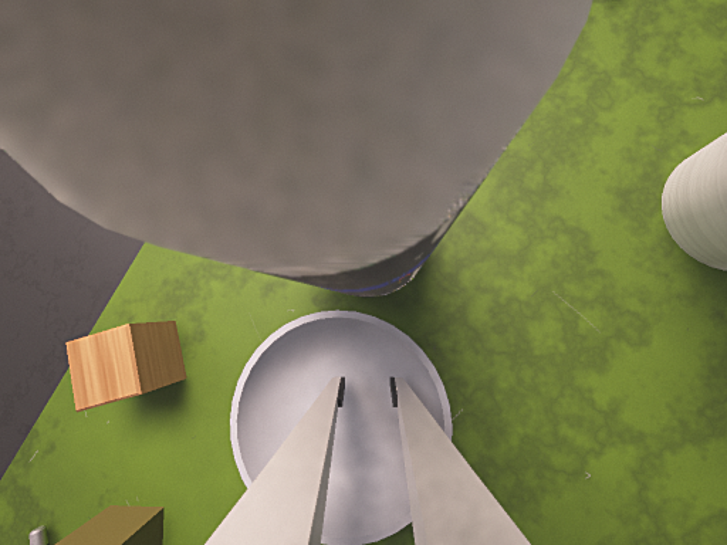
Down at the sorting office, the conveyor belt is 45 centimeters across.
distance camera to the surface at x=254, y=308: 16 centimeters
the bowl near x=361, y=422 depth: 15 centimeters
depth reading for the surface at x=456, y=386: 15 centimeters
